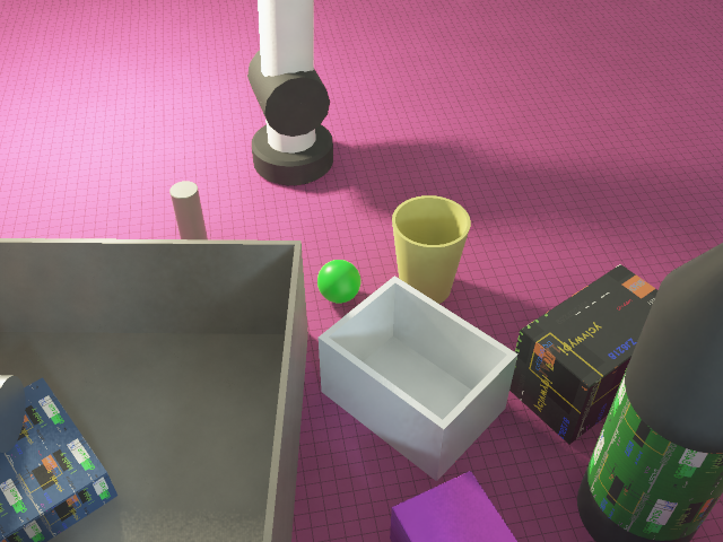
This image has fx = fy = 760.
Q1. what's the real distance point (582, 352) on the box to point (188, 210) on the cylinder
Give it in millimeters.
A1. 404 millimetres.

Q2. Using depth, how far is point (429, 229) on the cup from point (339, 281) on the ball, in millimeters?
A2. 106 millimetres.

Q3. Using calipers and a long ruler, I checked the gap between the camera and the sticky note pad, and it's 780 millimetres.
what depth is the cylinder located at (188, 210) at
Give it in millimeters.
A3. 765 millimetres.

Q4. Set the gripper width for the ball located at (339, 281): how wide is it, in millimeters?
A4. 40 millimetres.

